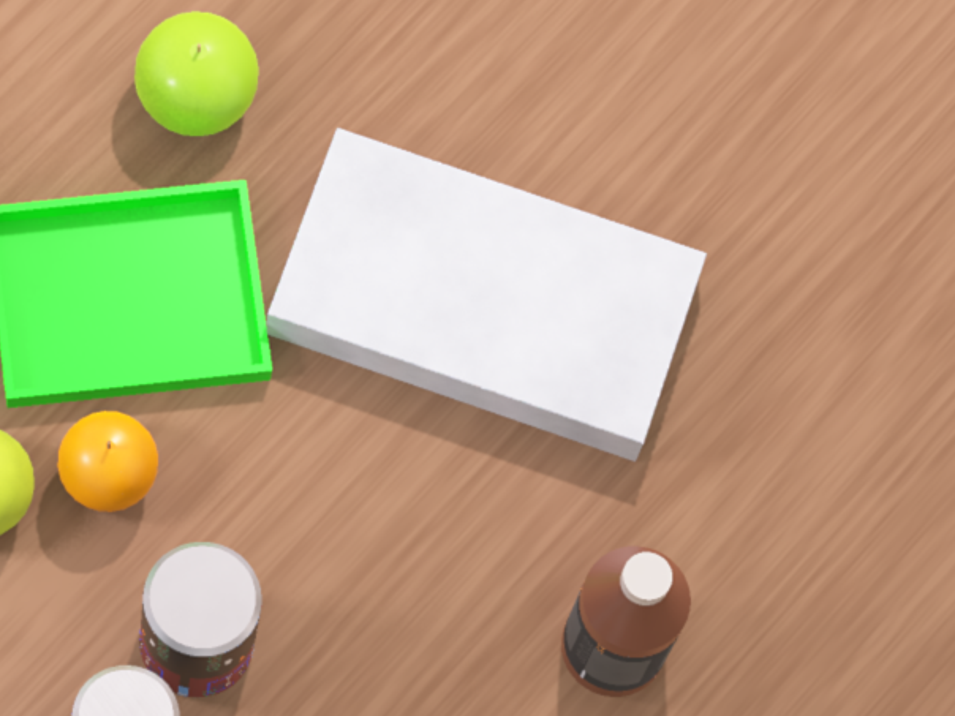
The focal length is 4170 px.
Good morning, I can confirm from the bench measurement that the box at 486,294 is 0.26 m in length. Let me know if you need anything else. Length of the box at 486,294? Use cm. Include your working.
Actual size ~ 26.0 cm (from the question)
So the length is 26.0 cm.
